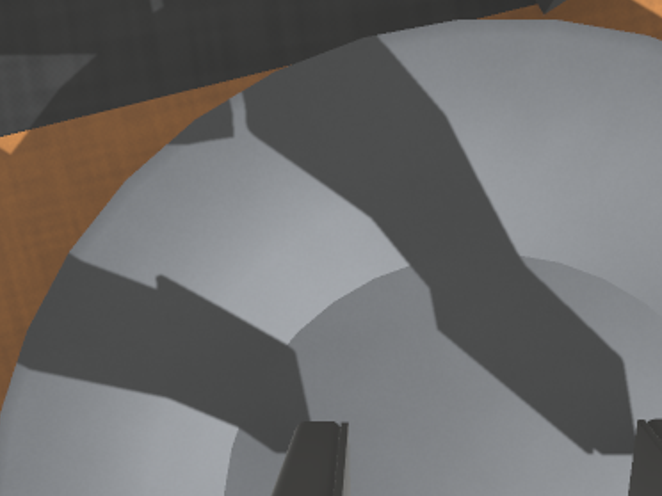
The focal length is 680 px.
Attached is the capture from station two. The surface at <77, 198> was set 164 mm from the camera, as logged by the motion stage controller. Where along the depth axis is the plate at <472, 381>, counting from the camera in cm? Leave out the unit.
15.2
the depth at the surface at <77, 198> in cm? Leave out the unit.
16.4
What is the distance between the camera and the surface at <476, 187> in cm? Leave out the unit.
14.7
